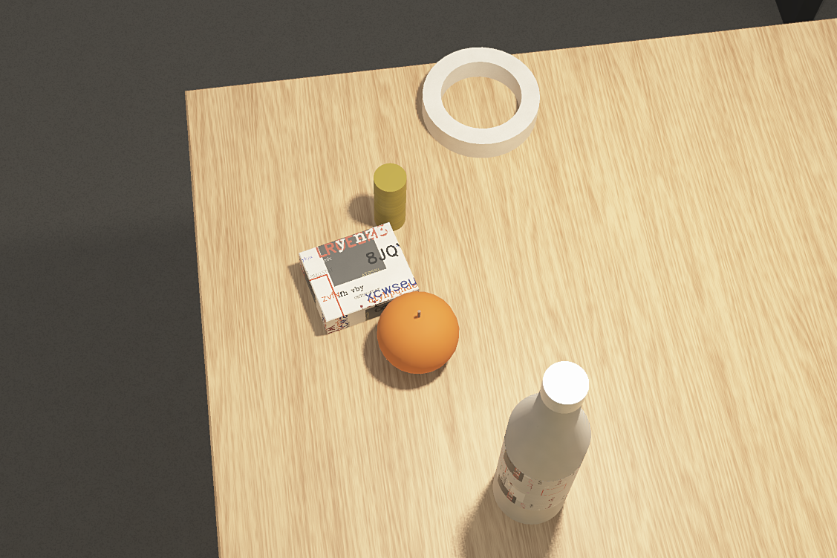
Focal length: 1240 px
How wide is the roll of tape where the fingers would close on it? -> 10.9 cm
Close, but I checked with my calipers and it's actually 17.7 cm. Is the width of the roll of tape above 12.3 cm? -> yes
